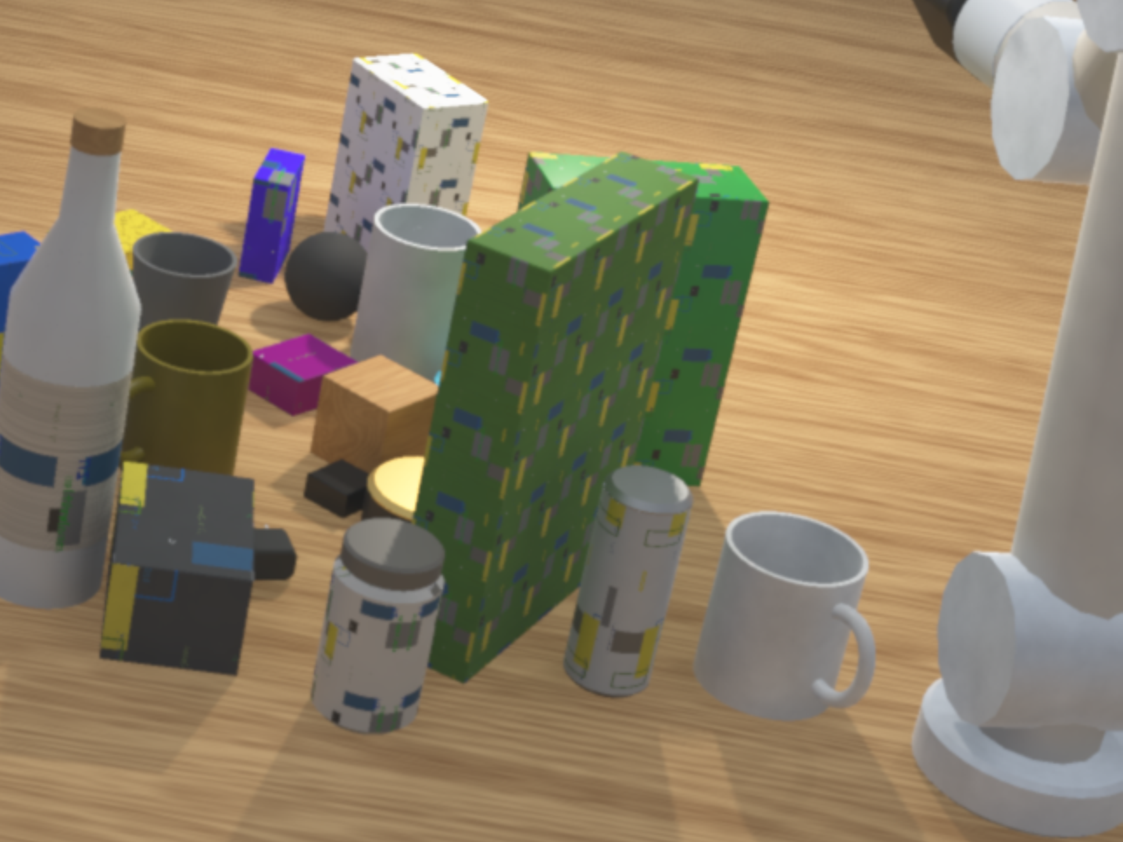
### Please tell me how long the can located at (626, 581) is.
0.14 metres

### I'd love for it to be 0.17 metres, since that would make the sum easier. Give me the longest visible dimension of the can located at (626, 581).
0.14 metres

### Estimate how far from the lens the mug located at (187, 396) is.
1.79 metres

